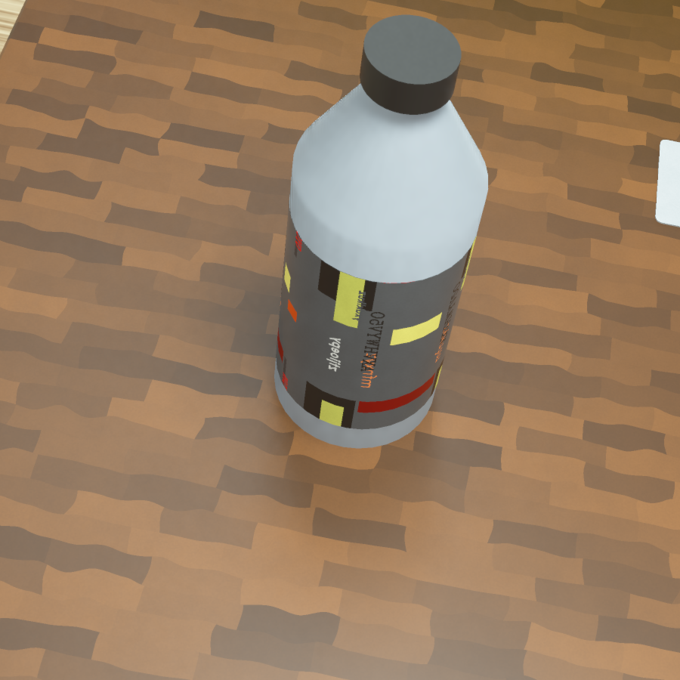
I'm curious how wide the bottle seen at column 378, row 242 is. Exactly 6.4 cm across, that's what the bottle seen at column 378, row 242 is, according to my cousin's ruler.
6.4 cm
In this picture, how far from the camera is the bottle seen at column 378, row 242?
44.2 cm.
